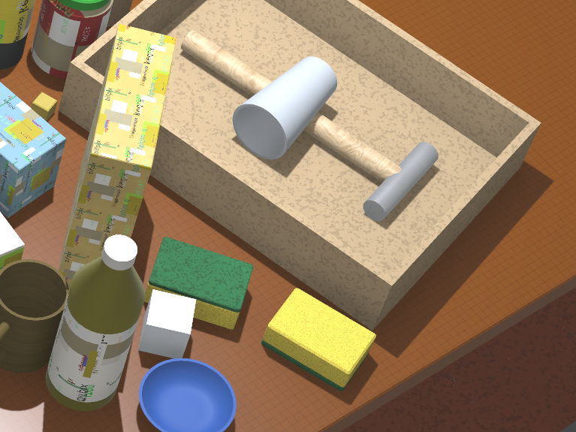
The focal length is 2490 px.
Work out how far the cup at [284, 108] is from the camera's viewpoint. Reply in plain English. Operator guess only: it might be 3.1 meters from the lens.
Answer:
Seen from the camera, the cup at [284, 108] lies at a depth of 2.55 meters.
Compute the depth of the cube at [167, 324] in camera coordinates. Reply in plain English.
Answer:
Along the camera's viewing axis, the cube at [167, 324] is 2.38 meters out.
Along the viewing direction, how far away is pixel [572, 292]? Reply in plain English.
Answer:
The camera sees pixel [572, 292] at a depth of 3.39 meters.
